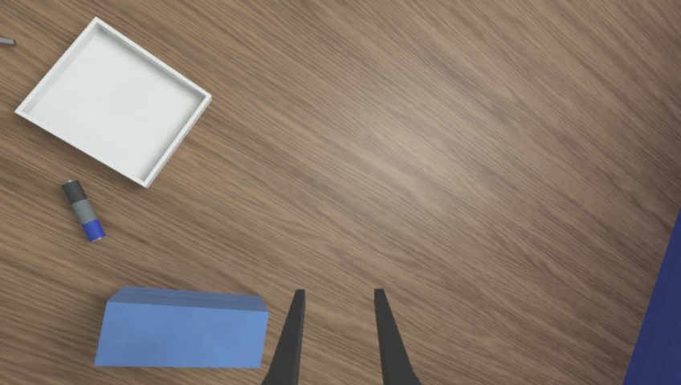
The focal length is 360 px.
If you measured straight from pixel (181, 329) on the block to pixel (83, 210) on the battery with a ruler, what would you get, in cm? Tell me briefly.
10.8 centimeters

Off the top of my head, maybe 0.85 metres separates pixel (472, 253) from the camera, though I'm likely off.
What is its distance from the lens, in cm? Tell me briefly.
37.3 centimeters or so.

